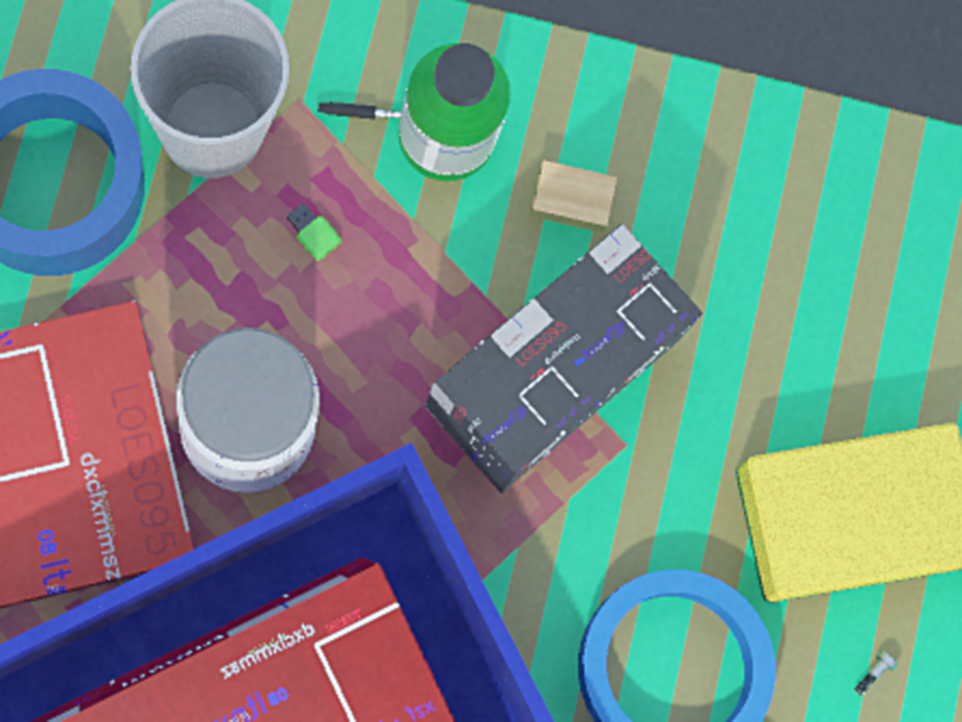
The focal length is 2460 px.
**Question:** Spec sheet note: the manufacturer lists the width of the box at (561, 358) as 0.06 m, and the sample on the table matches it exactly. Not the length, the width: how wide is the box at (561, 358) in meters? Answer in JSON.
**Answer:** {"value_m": 0.06}

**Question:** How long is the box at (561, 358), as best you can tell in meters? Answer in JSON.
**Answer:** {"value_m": 0.13}

